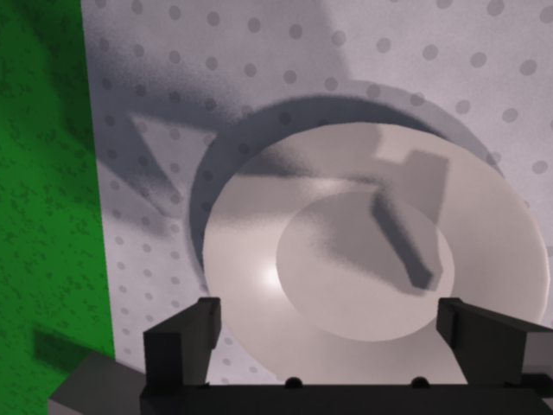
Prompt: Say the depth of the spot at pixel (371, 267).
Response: 182 mm

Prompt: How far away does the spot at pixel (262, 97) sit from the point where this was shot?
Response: 166 mm

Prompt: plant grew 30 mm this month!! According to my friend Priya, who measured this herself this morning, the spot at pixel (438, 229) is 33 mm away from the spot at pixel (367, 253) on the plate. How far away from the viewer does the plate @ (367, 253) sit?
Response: 181 mm

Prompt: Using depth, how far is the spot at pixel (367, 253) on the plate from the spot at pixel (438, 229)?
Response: 33 mm

